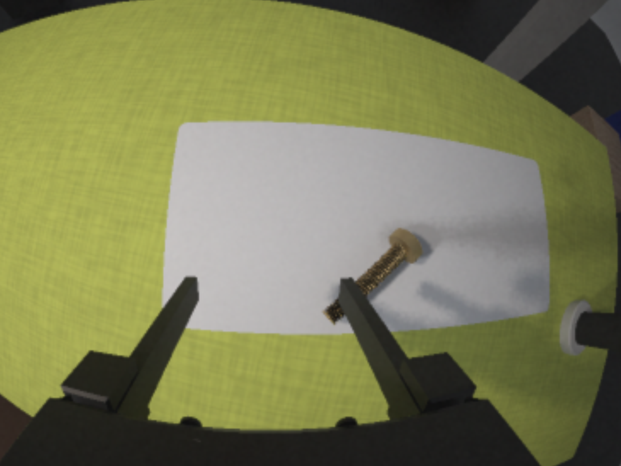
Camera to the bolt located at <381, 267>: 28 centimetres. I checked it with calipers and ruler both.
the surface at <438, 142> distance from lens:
33.9 centimetres
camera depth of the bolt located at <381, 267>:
28 centimetres
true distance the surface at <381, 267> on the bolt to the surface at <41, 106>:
52.8 centimetres
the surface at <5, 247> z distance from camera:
24.6 centimetres
